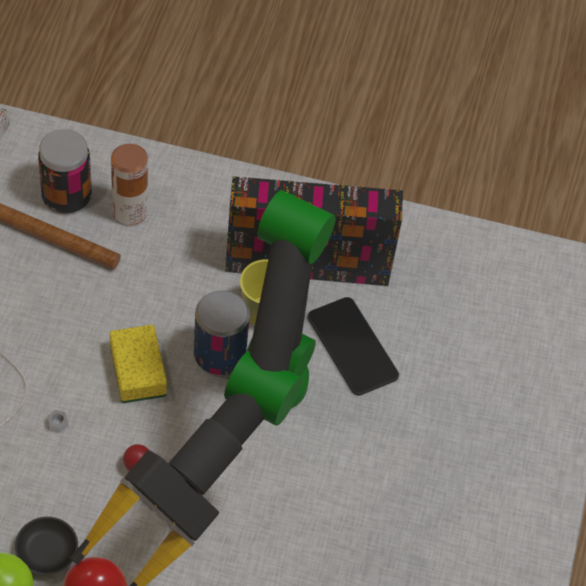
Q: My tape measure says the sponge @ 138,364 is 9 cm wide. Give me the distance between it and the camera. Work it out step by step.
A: True span: about 9.0 cm (as stated)
Opposite edges: (115, 368), (161, 359)
Span in the image = sqrt((161 - 115)^2 + (368 - 359)^2) = 47 px
Focal length: about 1700 px
Depth = focal length * true span / span in the image = 1700 * 9.0 / 47 = 325.5 cm
